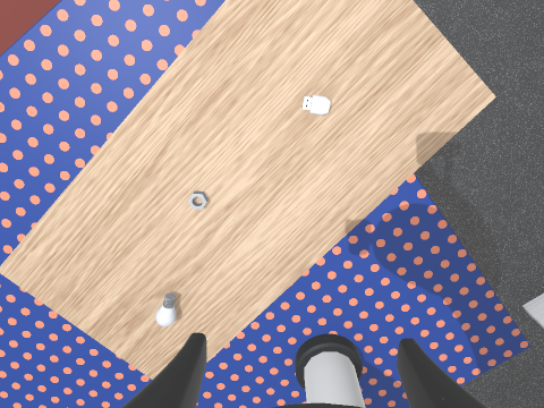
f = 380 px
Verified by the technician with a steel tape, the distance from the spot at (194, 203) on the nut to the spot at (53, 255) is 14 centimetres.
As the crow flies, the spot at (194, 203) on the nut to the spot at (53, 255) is 14 centimetres.
